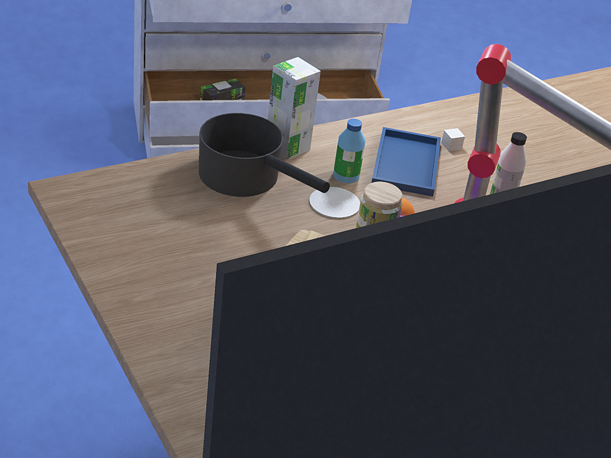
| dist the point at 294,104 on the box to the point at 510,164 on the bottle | 0.5 meters |
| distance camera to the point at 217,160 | 2.1 meters |
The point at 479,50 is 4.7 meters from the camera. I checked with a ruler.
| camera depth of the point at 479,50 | 4.7 meters |
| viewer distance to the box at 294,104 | 2.2 meters |
